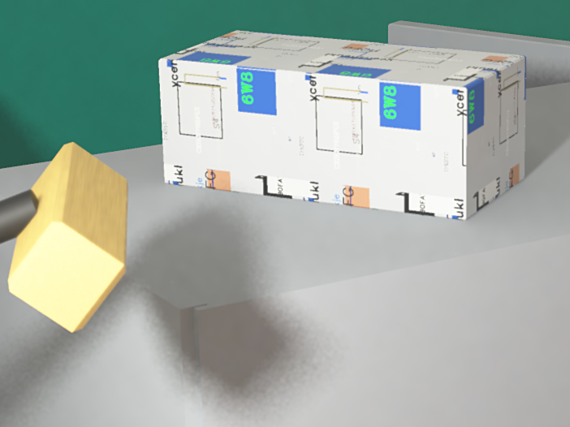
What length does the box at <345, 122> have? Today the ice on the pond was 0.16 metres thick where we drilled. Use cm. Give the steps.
Depth ≈ 82.5 cm
Edge pixels: (161, 108), (524, 140)
Size in the image = √((524 - 161)² + (140 - 108)²) = 364 px
Focal length ≈ 1860 px
True size = depth × size in the image / focal length = 82.5 × 364 / 1860 = 16.1 cm
